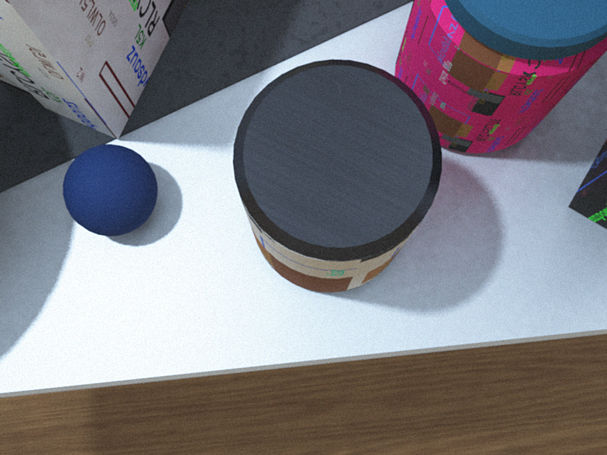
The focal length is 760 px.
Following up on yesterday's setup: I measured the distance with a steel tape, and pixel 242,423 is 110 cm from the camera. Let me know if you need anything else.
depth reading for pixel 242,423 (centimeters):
110
